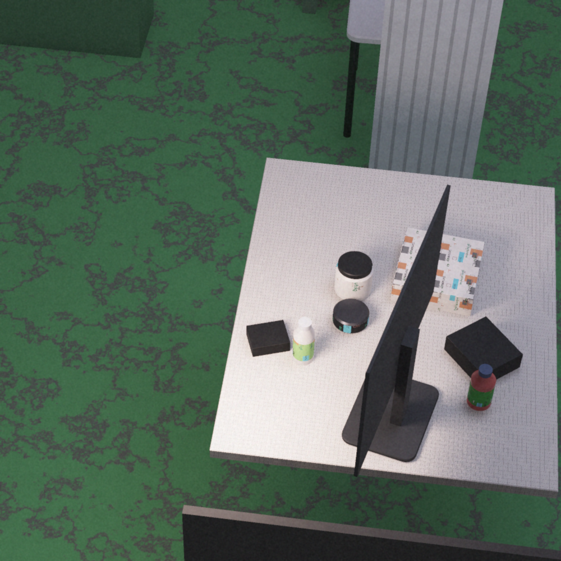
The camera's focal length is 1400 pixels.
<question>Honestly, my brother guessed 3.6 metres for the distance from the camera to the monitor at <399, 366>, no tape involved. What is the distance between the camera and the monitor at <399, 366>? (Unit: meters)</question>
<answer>2.92m.</answer>
